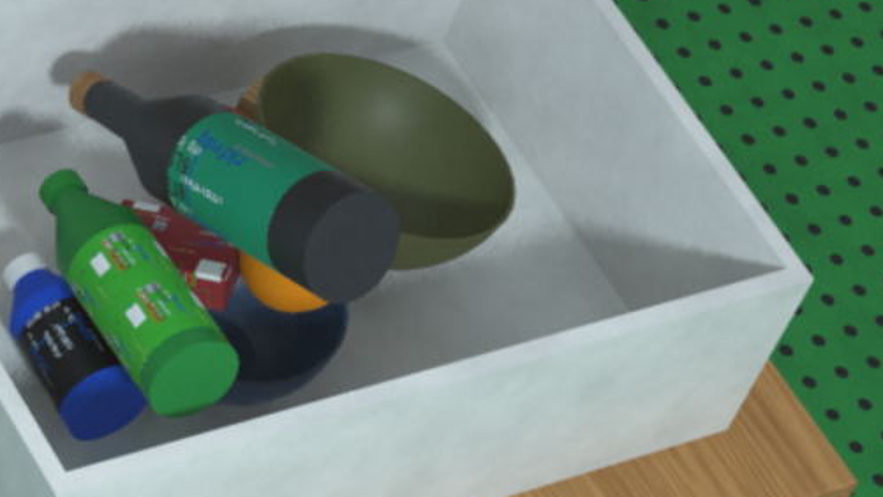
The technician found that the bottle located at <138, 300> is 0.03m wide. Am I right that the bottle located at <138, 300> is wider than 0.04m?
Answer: no
